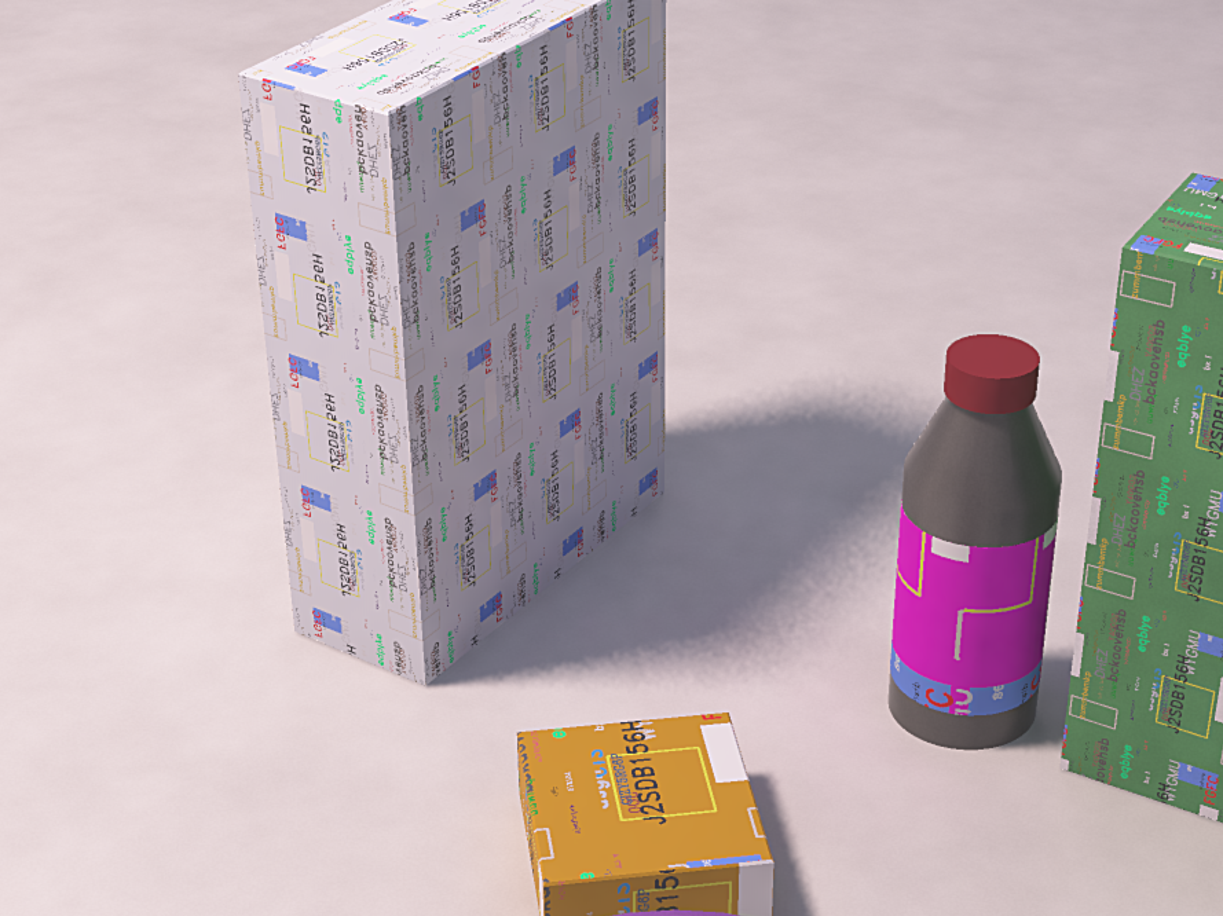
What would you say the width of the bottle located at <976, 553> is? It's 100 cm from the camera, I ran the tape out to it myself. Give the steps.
Distance = 100.0 cm (from the question)
Endpoints: (898, 536), (1055, 547)
Size in pixels = sqrt((1055 - 898)**2 + (547 - 536)**2) = 157 px
Focal length ~ 2340 px
Physical size = distance * size in pixels / focal length = 100.0 * 157 / 2340 = 6.7 cm
